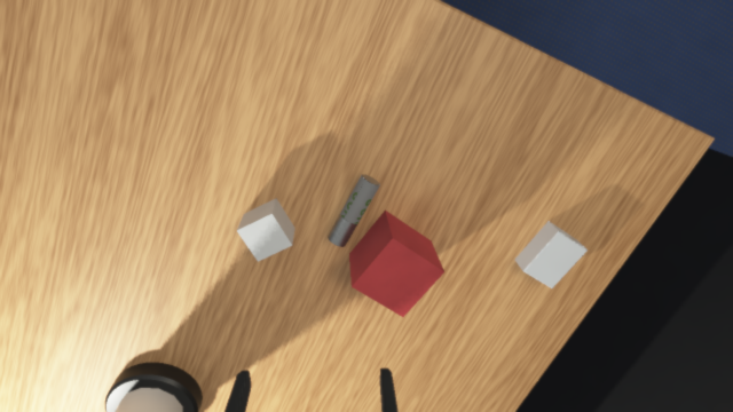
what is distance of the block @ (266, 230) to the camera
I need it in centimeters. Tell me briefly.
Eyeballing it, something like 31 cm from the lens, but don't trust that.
37.2 cm.

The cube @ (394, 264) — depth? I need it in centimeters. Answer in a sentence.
The cube @ (394, 264) sits about 36.8 cm away.

